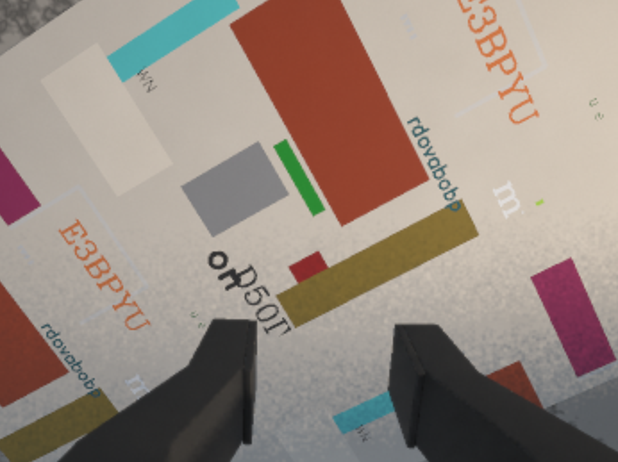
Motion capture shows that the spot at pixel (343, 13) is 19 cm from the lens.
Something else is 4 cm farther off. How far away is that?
23 cm
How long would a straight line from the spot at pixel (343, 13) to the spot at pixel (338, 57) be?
1.4 cm
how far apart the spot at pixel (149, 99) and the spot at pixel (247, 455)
15.6 cm
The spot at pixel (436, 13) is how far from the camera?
19 cm
